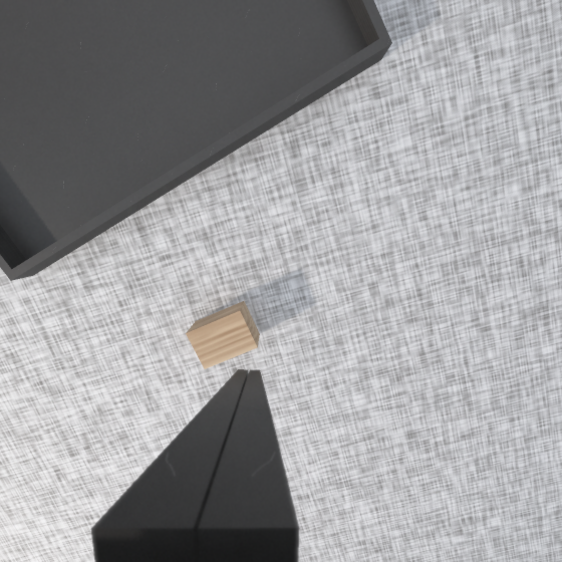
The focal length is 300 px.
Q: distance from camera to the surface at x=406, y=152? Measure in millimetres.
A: 190 millimeters
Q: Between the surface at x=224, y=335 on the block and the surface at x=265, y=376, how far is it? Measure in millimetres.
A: 53 millimeters
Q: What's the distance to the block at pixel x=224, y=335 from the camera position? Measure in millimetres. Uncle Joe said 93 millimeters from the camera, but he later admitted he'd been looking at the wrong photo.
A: 189 millimeters
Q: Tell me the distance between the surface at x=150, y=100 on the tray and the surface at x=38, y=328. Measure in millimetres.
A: 171 millimeters
